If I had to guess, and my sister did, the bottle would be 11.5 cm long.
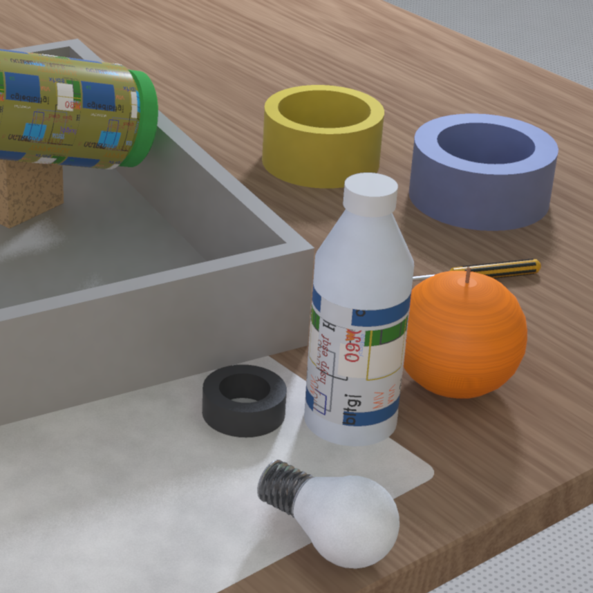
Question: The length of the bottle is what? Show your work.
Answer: Depth ≈ 87.7 cm
Edges: (346, 445), (373, 173)
Size in pixels = sqrt((373 - 346)^2 + (445 - 173)^2) = 273 px
Focal length ≈ 1490 px
Actual size = depth * size in pixels / focal length = 87.7 * 273 / 1490 = 16.1 cm
